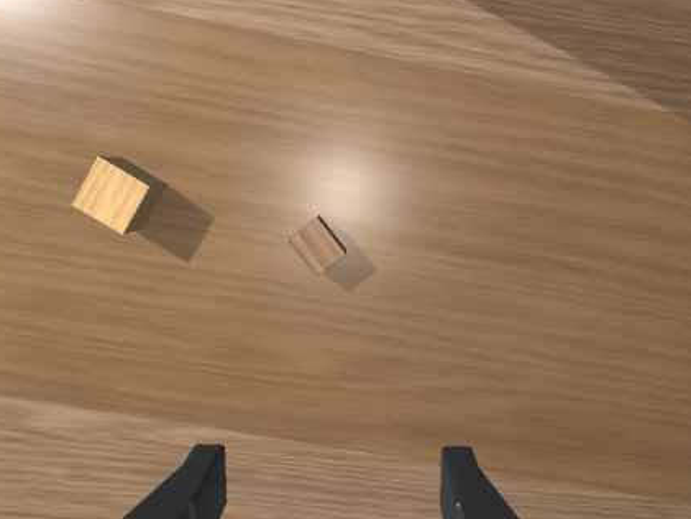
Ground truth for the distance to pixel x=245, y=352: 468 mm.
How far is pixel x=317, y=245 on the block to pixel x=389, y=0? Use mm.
around 195 millimetres
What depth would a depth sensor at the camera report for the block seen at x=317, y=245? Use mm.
around 427 millimetres
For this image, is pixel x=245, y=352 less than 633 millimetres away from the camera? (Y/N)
Y
